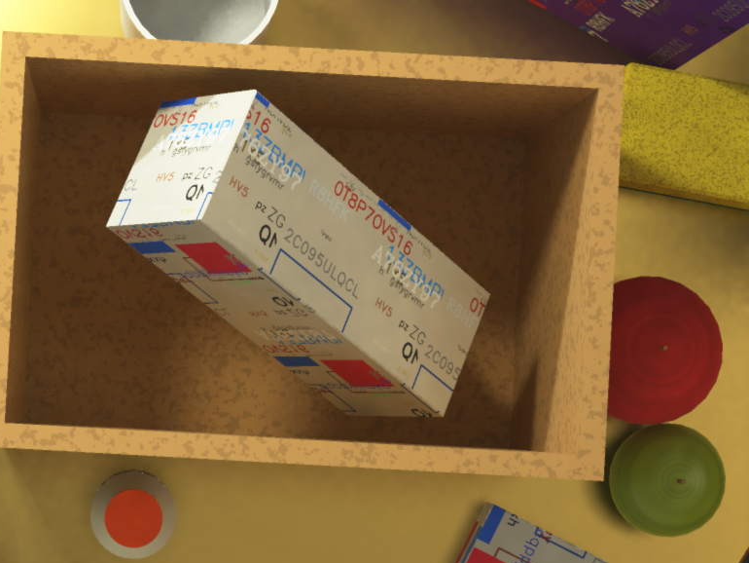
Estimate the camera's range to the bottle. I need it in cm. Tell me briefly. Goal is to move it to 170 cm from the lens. The bottle is at a depth of 127 cm.
